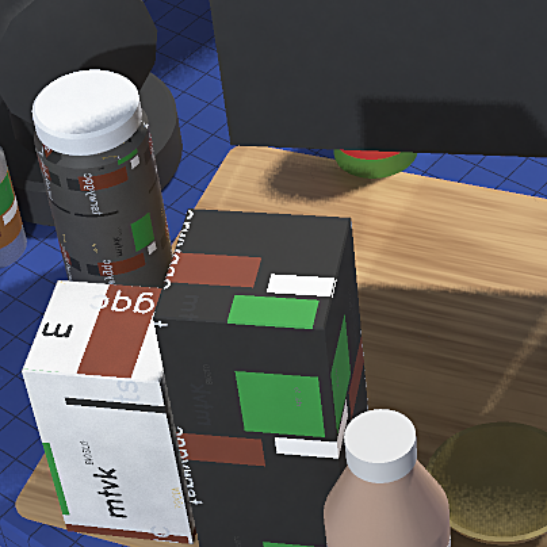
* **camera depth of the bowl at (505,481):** 96.6 centimeters
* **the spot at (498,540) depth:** 91.6 centimeters
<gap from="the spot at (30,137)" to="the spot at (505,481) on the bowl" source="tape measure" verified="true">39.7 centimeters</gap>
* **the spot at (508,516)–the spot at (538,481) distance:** 2.9 centimeters
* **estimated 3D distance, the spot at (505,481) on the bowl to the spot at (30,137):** 39.7 centimeters
